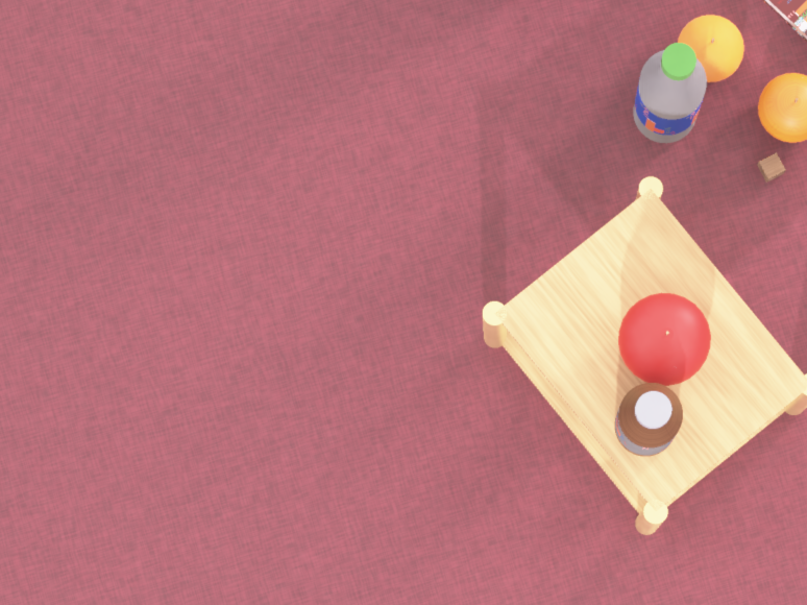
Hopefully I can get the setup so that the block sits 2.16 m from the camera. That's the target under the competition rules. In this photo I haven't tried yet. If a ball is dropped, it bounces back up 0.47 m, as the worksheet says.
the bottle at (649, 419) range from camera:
2.5 m
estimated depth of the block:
2.83 m
